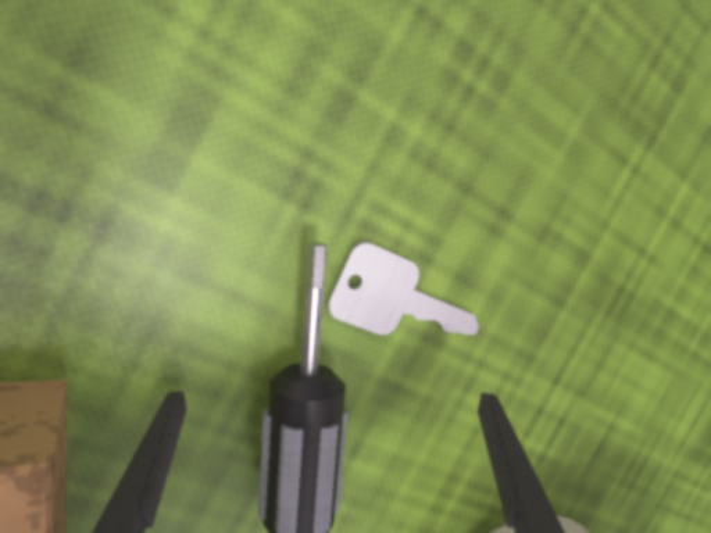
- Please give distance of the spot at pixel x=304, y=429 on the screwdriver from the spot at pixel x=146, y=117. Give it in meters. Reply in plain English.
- I'd say 0.076m.
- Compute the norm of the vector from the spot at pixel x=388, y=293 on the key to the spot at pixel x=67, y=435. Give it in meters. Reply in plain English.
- Looks like 0.082m.
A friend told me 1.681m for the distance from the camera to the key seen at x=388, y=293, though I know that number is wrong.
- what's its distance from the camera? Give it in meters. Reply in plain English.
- 0.152m.
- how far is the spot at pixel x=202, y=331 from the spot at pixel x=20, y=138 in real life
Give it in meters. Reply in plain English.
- approx 0.055m
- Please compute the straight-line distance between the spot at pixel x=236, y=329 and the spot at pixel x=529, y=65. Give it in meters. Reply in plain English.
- It comes to 0.101m.
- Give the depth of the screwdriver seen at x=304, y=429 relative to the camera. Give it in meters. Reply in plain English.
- Depth: 0.135m.
